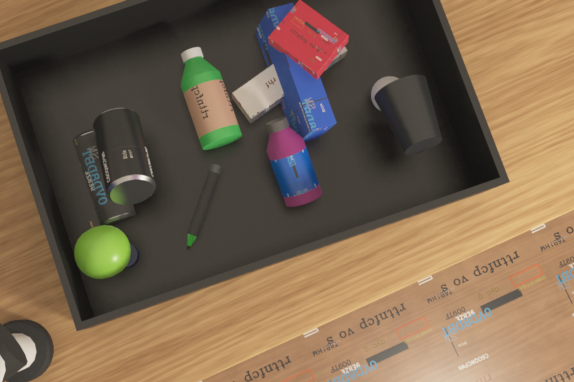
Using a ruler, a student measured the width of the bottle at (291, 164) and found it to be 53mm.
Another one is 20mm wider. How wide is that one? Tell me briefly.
It works out to 73mm.
